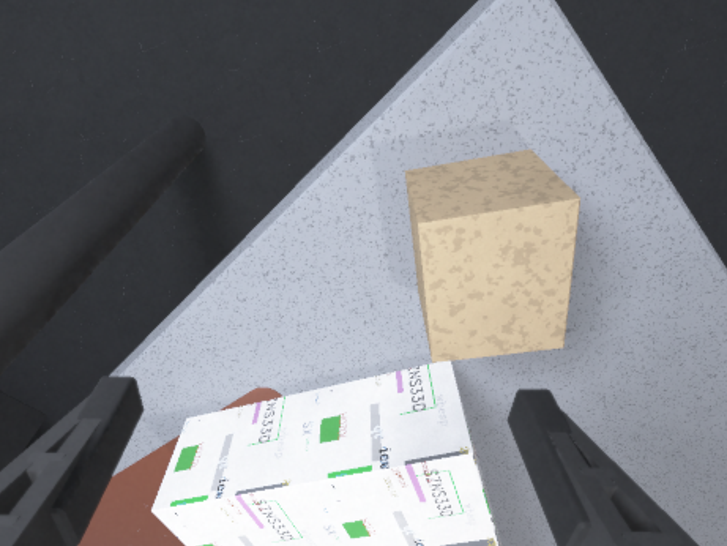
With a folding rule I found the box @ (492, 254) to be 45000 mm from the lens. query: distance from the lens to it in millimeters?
It looks closer to 179 mm, so I'd double-check that 45000 mm.
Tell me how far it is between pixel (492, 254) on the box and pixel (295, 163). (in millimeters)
969 mm.
